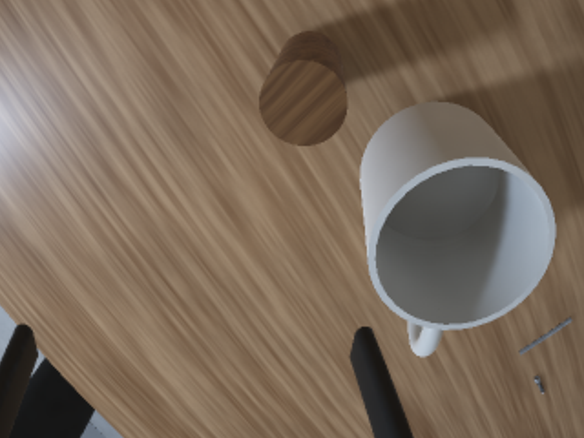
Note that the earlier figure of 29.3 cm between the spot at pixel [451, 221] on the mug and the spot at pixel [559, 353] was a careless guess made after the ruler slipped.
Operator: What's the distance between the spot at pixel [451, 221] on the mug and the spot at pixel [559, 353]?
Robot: 13.7 cm
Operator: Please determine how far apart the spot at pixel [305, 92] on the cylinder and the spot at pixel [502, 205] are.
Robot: 13.3 cm
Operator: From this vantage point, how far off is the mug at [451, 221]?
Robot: 26.9 cm
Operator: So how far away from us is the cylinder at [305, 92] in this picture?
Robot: 17.1 cm
